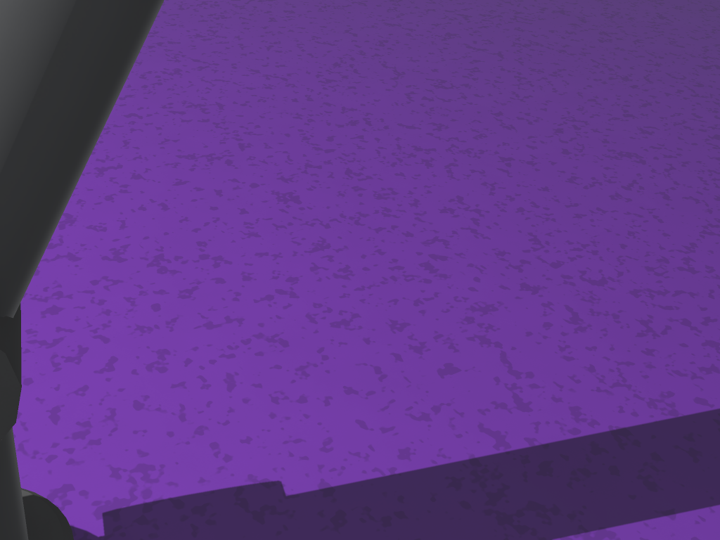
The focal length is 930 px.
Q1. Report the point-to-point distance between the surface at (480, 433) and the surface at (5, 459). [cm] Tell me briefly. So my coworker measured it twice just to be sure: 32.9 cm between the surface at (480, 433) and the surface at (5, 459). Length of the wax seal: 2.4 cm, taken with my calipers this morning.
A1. Straight line: 32.9 cm.

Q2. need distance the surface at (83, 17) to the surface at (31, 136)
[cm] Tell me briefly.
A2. It comes to 4.7 cm.

